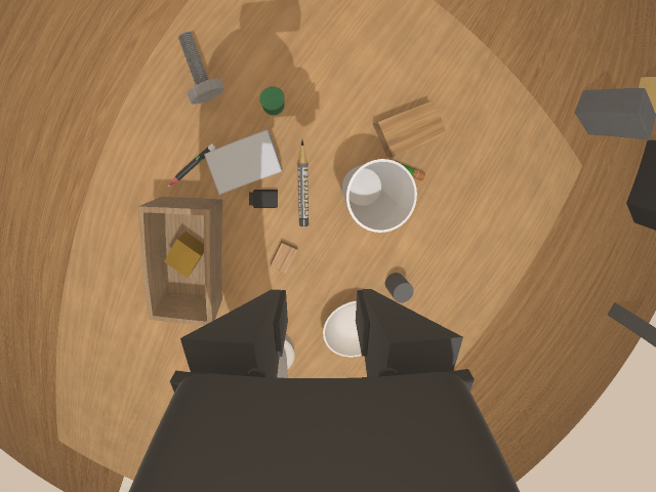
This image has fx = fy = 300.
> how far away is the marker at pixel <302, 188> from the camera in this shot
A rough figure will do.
41 centimeters.
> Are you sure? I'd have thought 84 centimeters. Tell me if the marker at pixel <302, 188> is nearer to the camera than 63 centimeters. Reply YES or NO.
YES.
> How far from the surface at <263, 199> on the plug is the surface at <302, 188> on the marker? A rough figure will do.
6 centimeters.
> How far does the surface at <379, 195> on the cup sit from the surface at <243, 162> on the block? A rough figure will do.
20 centimeters.
